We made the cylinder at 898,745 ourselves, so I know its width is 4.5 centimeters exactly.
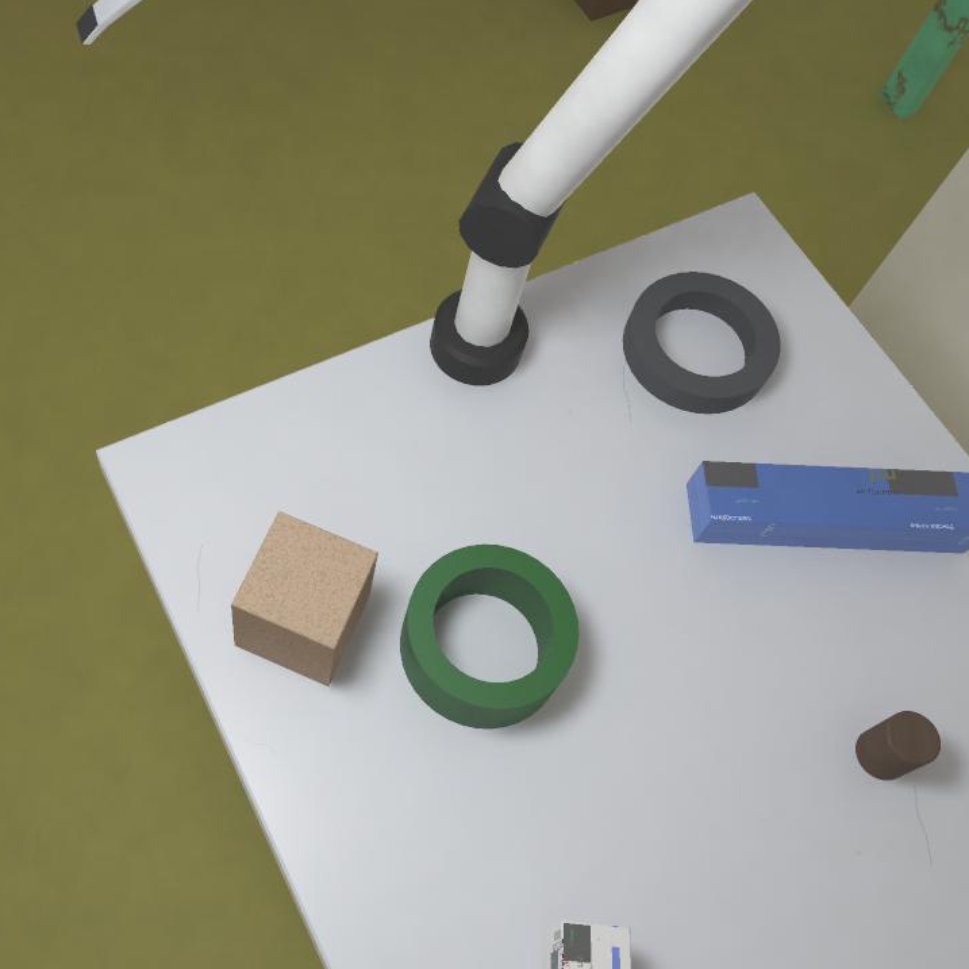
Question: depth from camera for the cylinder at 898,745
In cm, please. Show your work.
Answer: Physical size: about 4.5 cm (your figure)
Opposite edges: (885, 720), (910, 771)
Size in the image = sqrt((910 - 885)^2 + (771 - 720)^2) = 57 px
Focal length: about 1190 px
Depth = focal length * physical size / size in the image = 1190 * 4.5 / 57 = 93.9 cm
